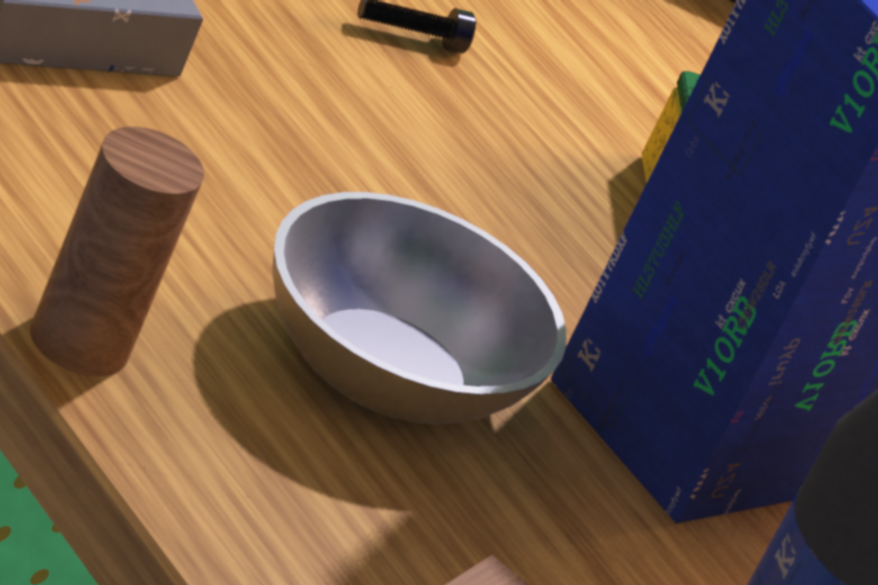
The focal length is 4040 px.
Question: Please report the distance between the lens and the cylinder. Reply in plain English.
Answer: Seen from the camera, the cylinder lies at a depth of 116.6 cm.

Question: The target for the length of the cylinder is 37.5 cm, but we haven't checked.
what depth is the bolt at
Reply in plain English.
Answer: The range from the camera to the bolt is 140.6 cm.

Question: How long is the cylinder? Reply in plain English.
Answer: The true length of the cylinder, not its pixel size, is 7.6 cm.

